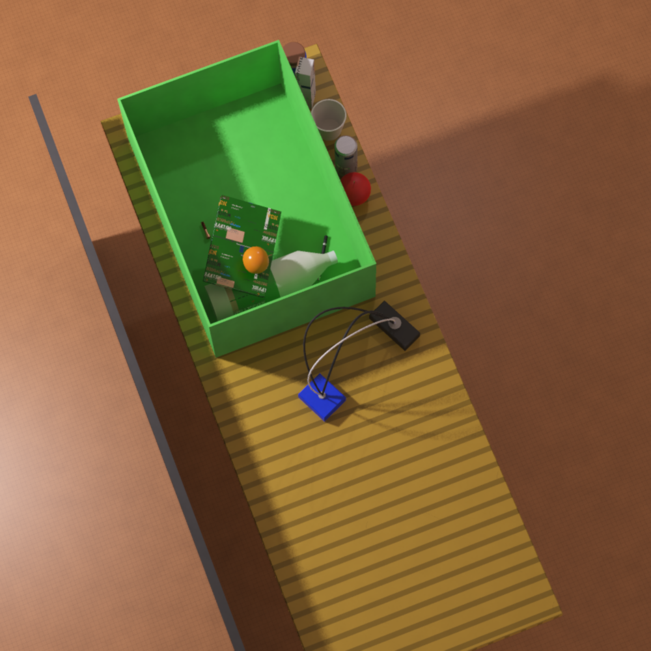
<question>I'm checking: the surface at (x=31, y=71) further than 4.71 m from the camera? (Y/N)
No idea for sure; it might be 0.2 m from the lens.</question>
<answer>Y</answer>
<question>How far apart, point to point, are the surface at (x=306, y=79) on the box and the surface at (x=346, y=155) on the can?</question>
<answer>0.21 m</answer>
